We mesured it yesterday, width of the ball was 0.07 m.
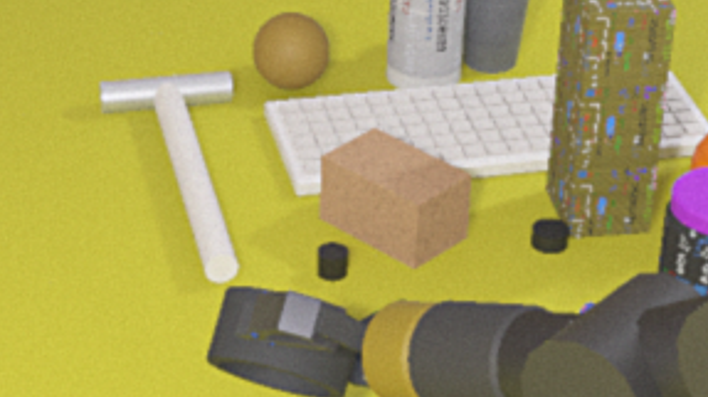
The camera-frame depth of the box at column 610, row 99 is 1.82 m.
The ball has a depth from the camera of 2.04 m.
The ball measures 0.07 m across.
